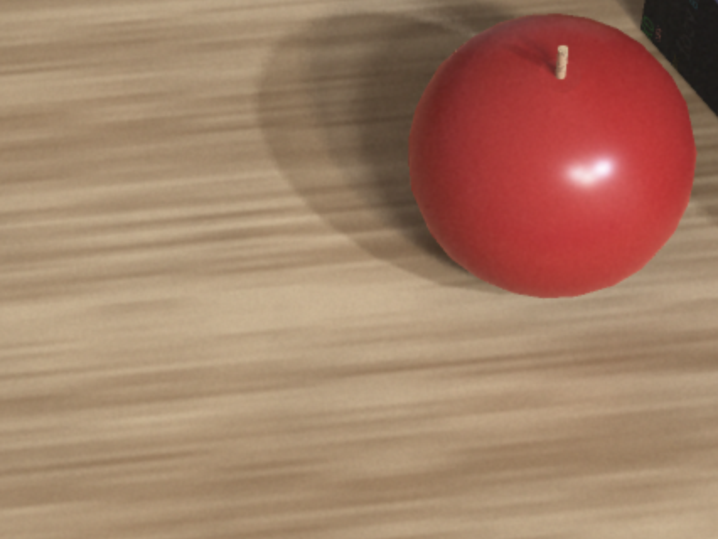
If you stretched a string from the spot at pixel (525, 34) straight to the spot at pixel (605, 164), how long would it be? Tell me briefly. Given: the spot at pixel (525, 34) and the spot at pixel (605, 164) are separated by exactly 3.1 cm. 3.1 cm, going by the figure you gave.
